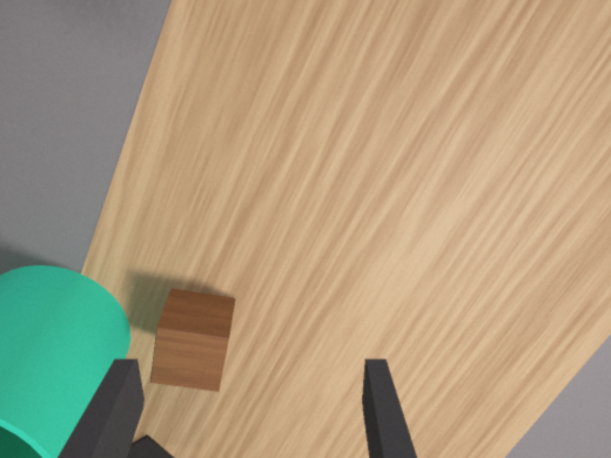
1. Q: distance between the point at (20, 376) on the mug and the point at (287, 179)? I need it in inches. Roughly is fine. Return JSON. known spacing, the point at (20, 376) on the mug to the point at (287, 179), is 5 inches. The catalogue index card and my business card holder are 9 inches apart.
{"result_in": 5}
